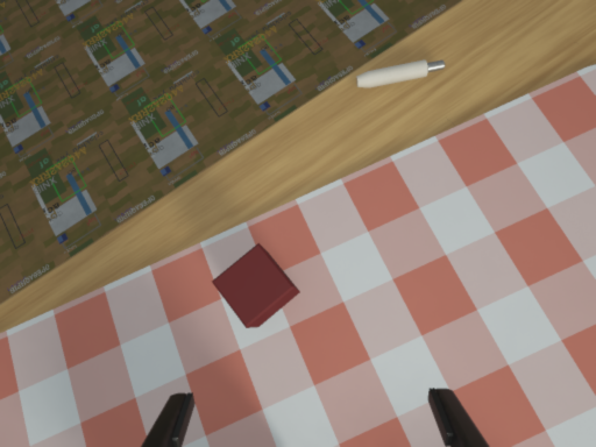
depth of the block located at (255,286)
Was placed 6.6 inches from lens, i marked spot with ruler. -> 6.6 inches
